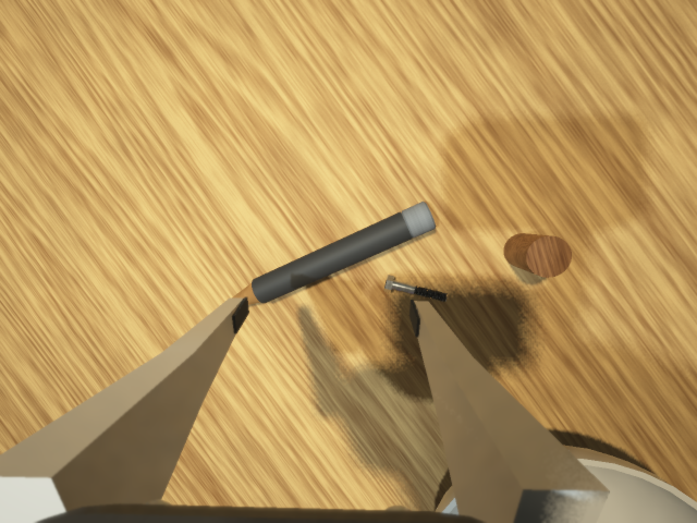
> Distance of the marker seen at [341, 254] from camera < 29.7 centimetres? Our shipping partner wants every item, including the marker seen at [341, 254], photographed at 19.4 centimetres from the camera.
Yep
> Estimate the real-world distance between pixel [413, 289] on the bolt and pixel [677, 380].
Around 15.9 centimetres
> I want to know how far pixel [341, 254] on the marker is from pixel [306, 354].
Around 7.8 centimetres
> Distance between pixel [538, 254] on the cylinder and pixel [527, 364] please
Around 8 centimetres
